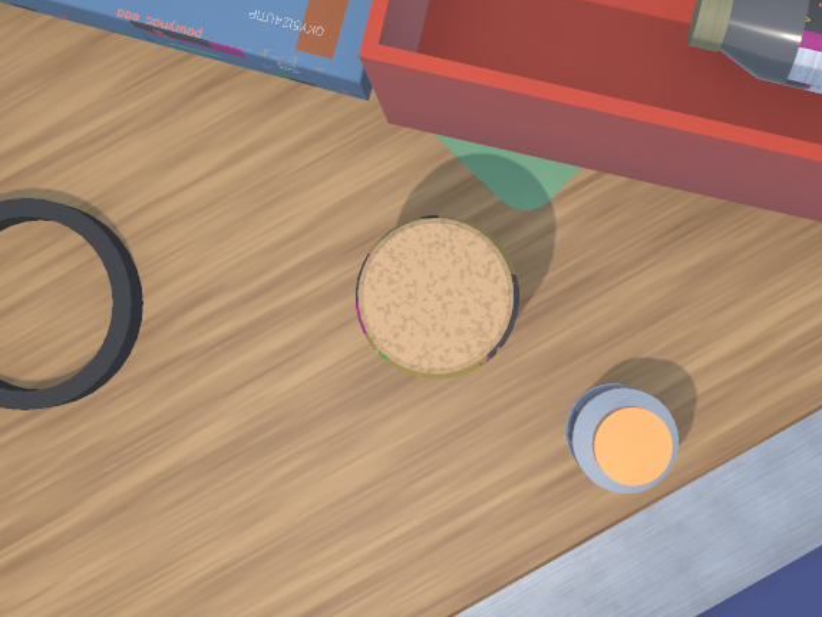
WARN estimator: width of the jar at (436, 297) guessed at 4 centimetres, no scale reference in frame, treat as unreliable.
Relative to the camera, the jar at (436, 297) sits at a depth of 56 centimetres.
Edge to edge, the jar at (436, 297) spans 6 centimetres.
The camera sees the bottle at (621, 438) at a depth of 60 centimetres.
